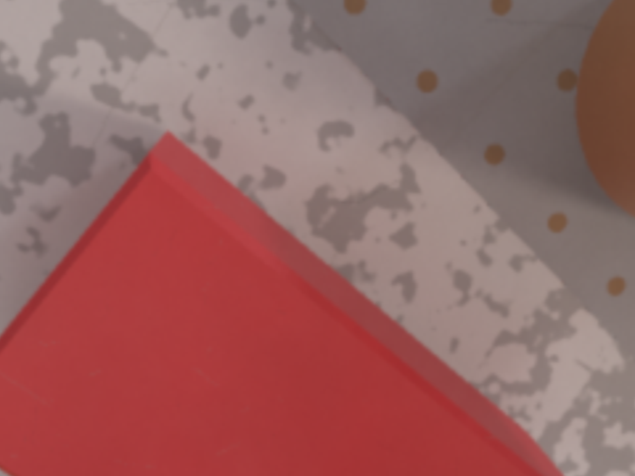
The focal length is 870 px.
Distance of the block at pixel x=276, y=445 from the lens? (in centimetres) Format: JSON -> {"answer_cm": 12.5}
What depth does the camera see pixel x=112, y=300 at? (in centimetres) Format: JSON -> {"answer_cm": 11.9}
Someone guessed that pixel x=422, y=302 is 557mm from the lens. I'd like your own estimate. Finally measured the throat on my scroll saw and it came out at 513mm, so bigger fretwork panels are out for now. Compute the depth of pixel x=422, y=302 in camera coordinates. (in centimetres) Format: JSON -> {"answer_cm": 17.1}
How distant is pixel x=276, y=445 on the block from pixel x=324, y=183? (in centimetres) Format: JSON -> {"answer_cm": 5.7}
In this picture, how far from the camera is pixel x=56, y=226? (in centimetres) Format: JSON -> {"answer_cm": 16.1}
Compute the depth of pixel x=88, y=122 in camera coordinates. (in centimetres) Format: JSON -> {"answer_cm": 15.9}
